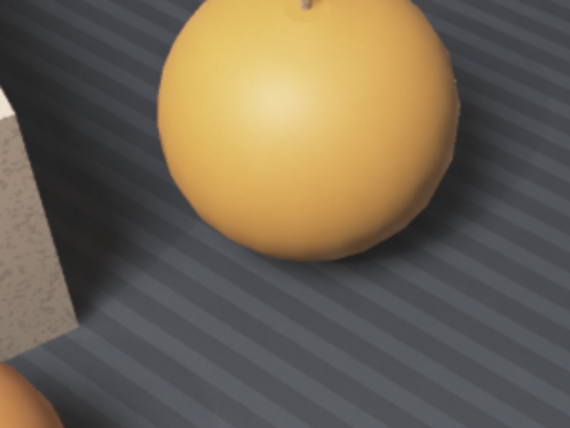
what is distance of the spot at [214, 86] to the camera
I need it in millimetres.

around 249 mm

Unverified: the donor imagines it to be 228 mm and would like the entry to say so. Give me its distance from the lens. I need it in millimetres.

around 249 mm

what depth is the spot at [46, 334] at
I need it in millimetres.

around 276 mm

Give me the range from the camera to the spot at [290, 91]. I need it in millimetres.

around 243 mm

